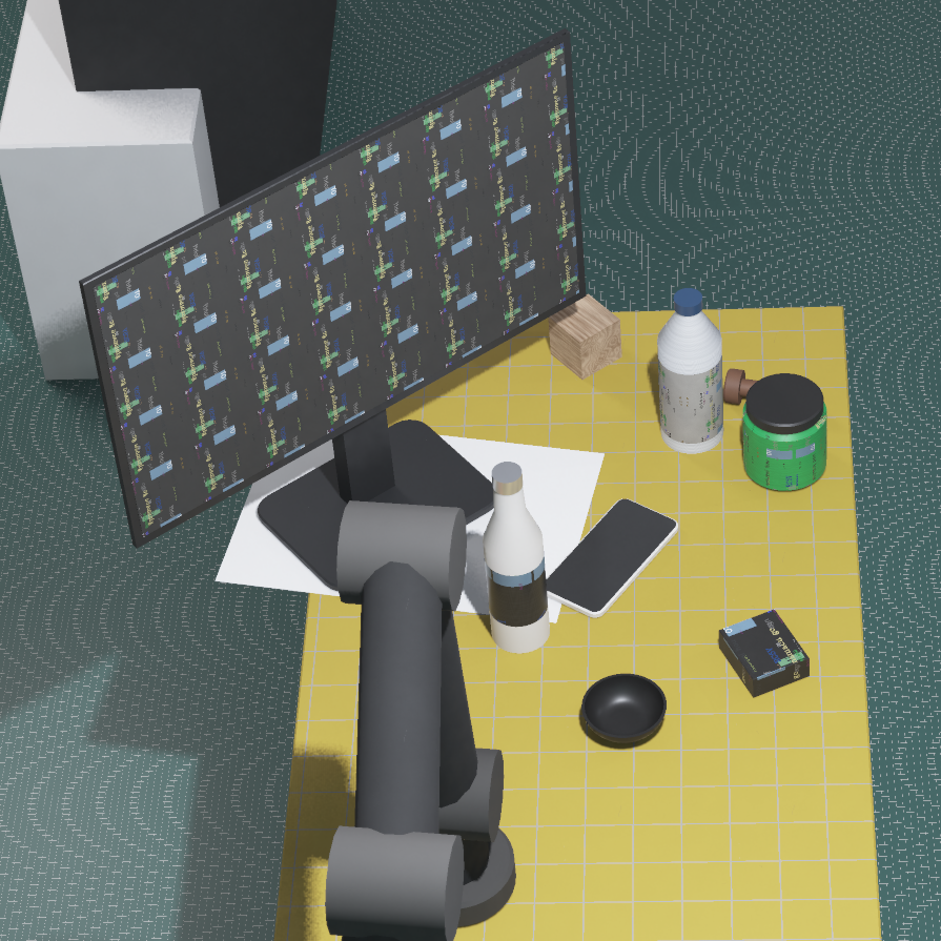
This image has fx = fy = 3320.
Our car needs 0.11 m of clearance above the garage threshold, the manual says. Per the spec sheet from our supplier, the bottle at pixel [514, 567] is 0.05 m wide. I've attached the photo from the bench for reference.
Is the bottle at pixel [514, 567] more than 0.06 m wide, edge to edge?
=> no
